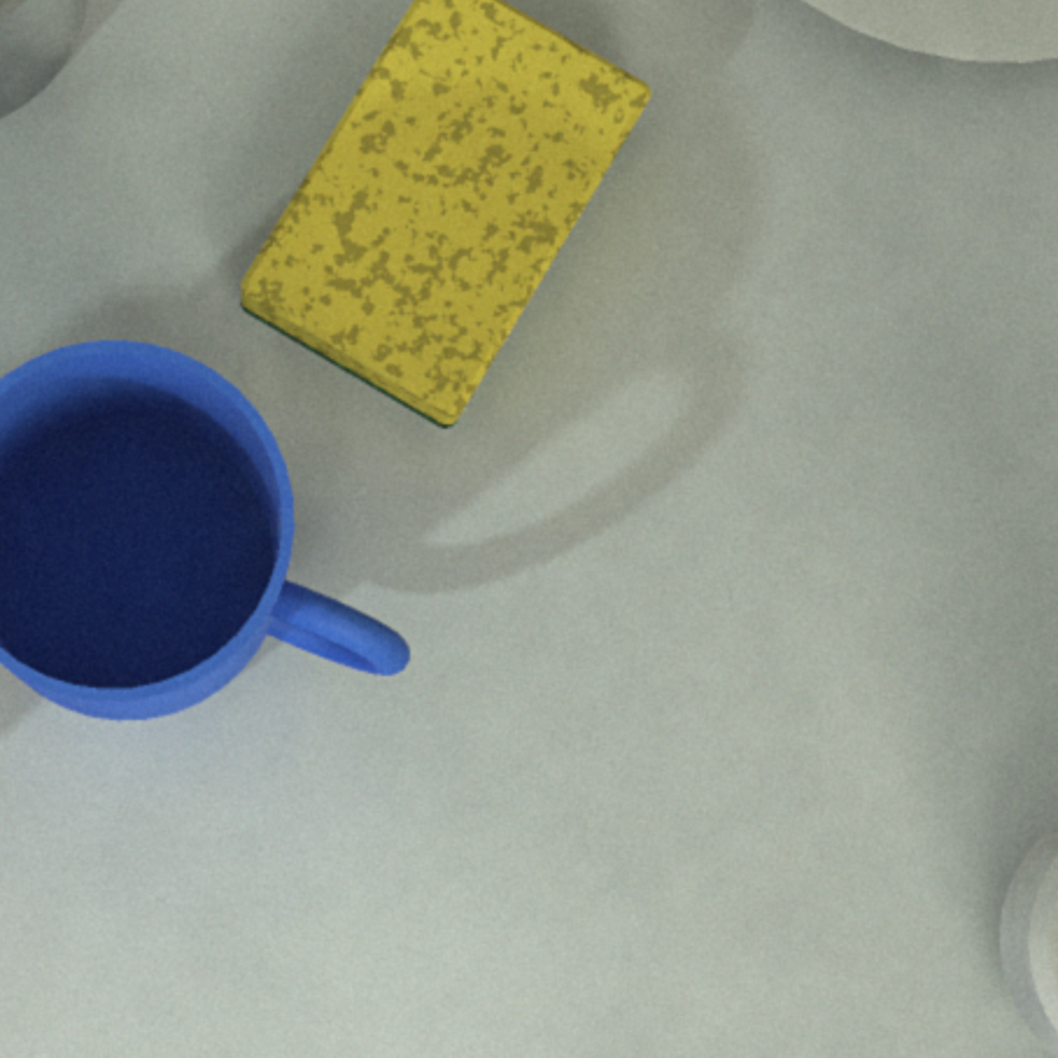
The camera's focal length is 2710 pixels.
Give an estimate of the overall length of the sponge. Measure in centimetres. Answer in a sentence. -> Along its longest axis, the sponge measures 11 centimeters.
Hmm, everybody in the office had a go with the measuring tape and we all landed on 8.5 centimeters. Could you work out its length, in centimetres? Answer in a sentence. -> Along its longest axis, the sponge measures 8.5 centimeters.
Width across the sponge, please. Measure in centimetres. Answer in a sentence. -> The sponge measures 5.4 centimeters across.
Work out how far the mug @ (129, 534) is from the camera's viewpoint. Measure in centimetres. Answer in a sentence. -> The mug @ (129, 534) sits 58.1 centimeters from the camera.
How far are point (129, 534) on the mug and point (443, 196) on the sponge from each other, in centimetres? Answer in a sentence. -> The 3D distance between point (129, 534) on the mug and point (443, 196) on the sponge comes to 9.8 centimeters.
